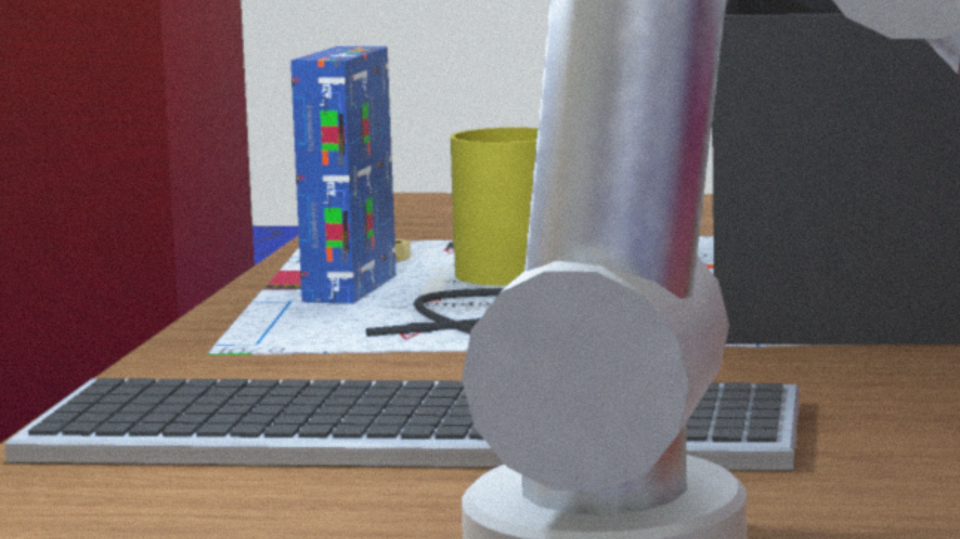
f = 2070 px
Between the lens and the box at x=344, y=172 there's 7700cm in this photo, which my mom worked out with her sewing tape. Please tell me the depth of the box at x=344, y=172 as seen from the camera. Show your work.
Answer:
7700cm can't be right, so I'll go by the picture.
True size ≈ 18.8 cm
Opposite edges: (338, 46), (350, 303)
Apparent size = √((350 - 338)² + (303 - 46)²) = 257 px
Depth = focal length × true size / apparent size = 2070 × 18.8 / 257 = 151.4 cm
